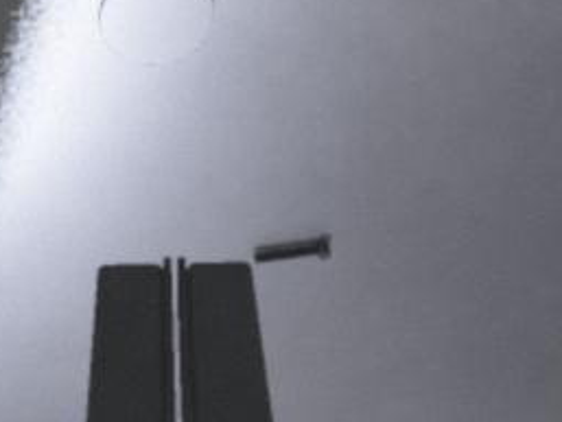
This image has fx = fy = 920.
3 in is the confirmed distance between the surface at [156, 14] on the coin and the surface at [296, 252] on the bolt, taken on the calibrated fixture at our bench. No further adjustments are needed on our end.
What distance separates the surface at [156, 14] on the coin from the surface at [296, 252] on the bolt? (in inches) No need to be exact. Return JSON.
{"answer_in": 3}
